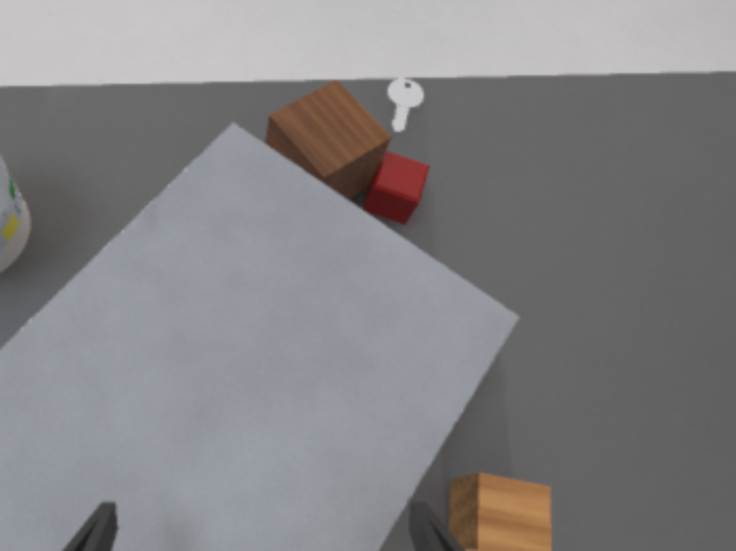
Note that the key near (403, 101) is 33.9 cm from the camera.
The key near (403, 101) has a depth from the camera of 33.9 cm.
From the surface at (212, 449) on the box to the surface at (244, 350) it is 3.3 cm.
